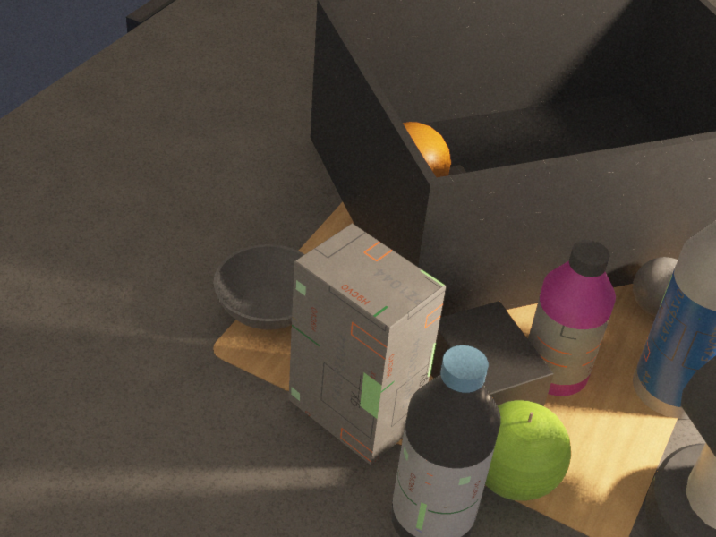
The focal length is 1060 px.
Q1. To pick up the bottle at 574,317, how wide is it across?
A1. approximately 58 millimetres

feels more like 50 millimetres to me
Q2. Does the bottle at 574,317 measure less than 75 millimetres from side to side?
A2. yep

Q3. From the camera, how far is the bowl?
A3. approximately 983 millimetres

